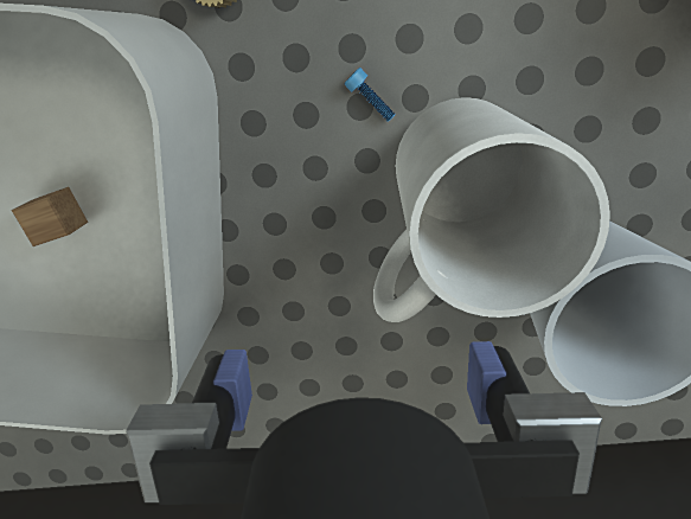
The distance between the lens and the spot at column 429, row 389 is 342 mm.
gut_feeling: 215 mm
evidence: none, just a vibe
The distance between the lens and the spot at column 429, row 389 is 342 mm.
